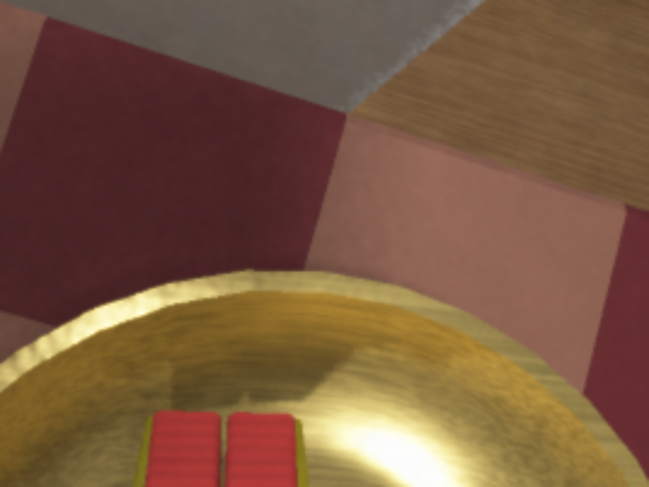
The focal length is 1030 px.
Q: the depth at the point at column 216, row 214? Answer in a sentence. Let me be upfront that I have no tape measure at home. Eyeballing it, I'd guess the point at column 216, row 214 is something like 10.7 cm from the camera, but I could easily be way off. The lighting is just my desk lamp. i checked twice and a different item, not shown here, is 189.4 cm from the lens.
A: The point at column 216, row 214 sits about 18.3 cm away.
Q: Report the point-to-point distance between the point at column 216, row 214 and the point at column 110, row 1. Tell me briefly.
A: Looks like 60.5 cm.
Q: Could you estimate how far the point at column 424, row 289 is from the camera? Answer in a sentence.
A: It's about 19 cm away.
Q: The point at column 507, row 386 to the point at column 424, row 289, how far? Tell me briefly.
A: approx 3.1 cm
